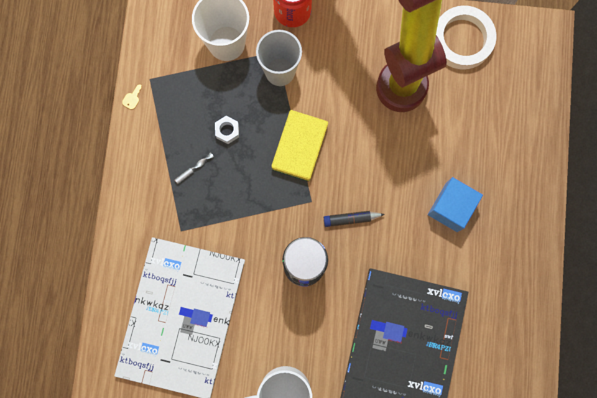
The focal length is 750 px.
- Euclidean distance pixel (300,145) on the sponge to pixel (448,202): 26 centimeters
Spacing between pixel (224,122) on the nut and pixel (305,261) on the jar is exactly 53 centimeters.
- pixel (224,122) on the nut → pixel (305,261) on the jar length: 53 centimeters
